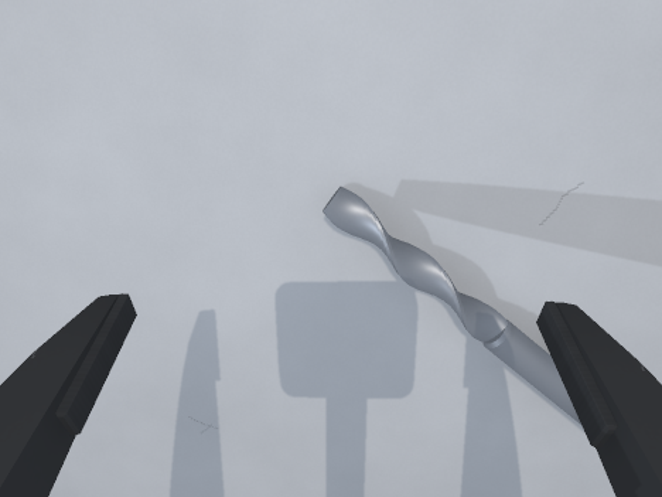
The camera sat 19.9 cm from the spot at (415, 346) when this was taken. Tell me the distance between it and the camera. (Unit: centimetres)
19.9 cm.
